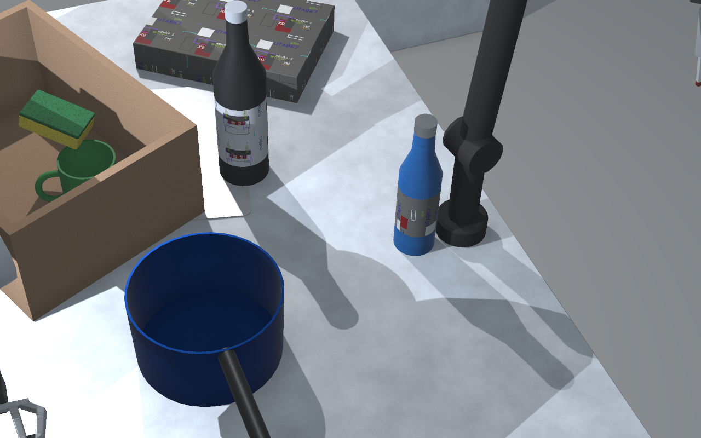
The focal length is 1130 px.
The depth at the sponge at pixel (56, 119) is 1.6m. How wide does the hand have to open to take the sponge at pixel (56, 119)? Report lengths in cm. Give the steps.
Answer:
Depth ≈ 160.0 cm (from the question)
Opposite edges: (48, 138), (64, 100)
Apparent size = sqrt((64 - 48)^2 + (138 - 100)^2) = 41 px
Actual size = depth * apparent size / focal length = 160.0 * 41 / 1130 = 5.8 cm
